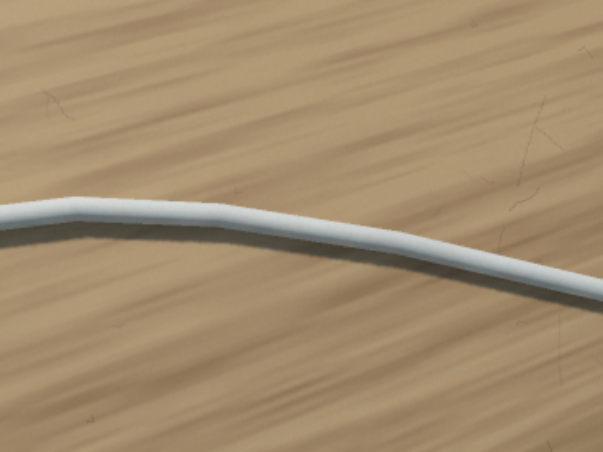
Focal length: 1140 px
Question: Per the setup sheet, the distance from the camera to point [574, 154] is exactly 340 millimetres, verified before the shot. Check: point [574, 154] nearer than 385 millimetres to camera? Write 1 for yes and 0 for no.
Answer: 1

